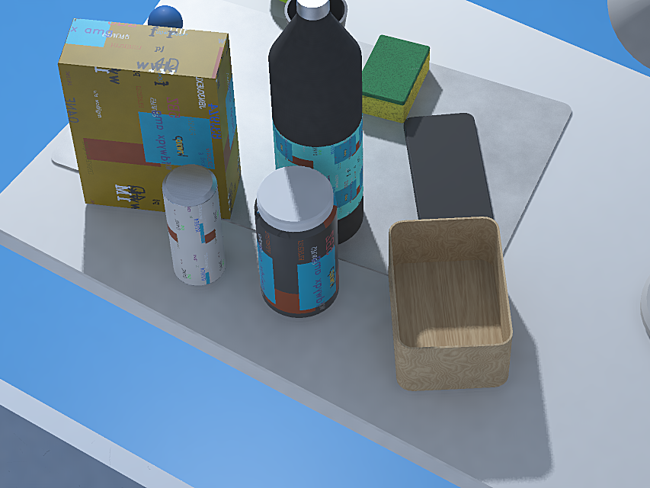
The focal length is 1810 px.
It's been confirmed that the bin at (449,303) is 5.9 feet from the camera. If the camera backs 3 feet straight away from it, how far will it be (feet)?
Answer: 8.9 feet.
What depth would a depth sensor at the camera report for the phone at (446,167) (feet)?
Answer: 6.2 feet.
